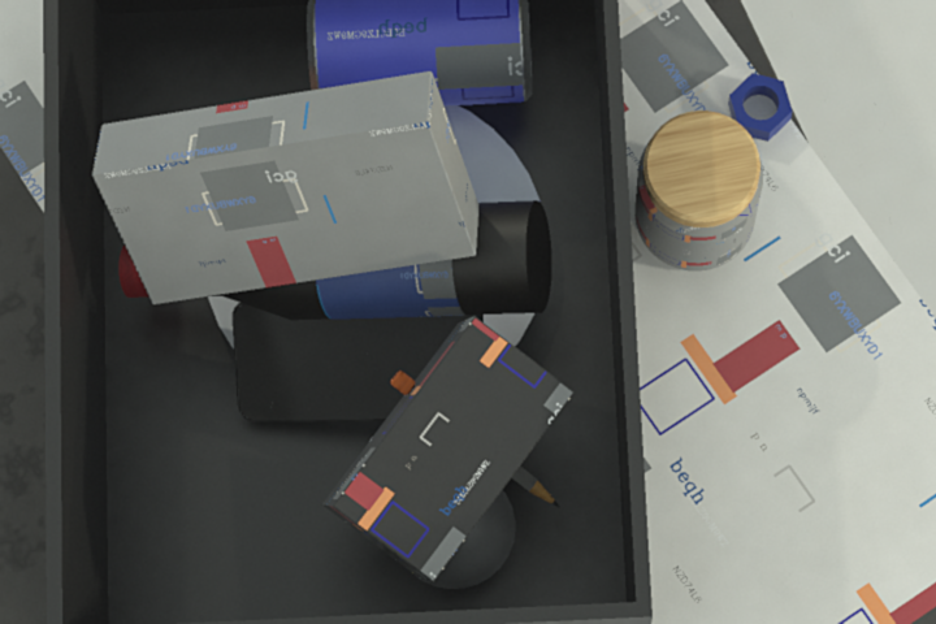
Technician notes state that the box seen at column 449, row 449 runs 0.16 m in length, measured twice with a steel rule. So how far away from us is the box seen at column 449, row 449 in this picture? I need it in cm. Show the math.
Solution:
True span = 16.0 cm (from the question)
Edge pixels: (376, 545), (520, 352)
Apparent span = √((520 − 376)² + (545 − 352)²) = 241 px
Focal length ≈ 3140 px
Distance from the camera = focal length × true span / apparent span = 3140 × 16.0 / 241 = 208.5 cm
